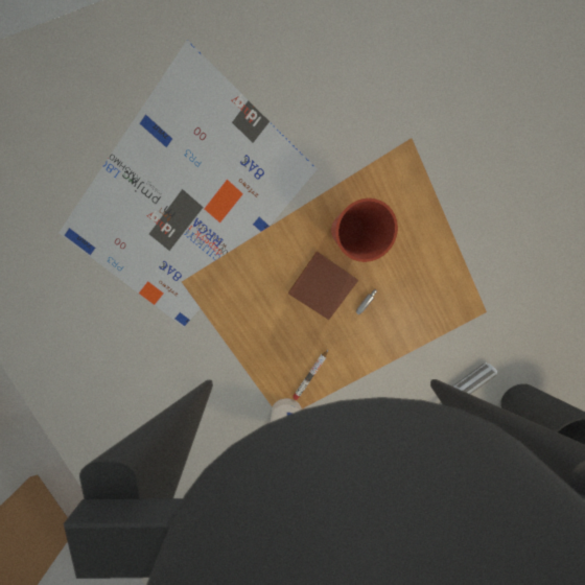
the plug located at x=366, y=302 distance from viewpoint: 15 inches.
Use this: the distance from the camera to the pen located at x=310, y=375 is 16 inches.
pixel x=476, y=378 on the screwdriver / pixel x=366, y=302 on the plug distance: 8.5 inches.
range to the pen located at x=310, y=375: 16 inches.
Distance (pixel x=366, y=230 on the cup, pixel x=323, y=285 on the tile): 3.7 inches.
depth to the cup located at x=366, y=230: 13.7 inches.
